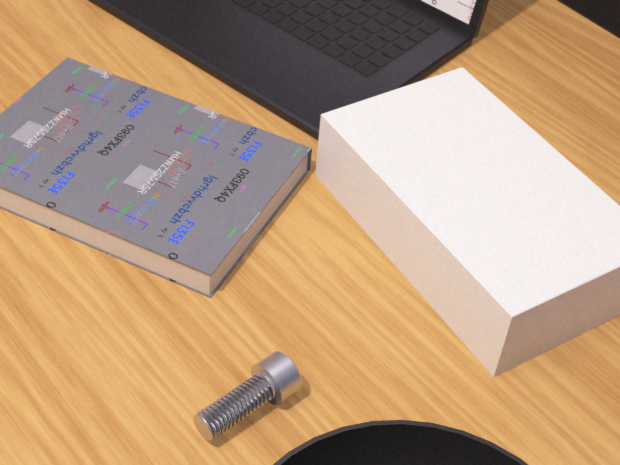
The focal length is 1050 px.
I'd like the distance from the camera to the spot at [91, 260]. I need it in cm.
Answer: 77.5 centimeters
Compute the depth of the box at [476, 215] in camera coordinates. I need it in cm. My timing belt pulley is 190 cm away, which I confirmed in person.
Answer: 74.3 centimeters
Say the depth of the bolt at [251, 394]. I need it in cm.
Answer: 67.1 centimeters
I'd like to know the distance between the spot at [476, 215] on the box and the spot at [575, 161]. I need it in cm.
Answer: 19.2 centimeters
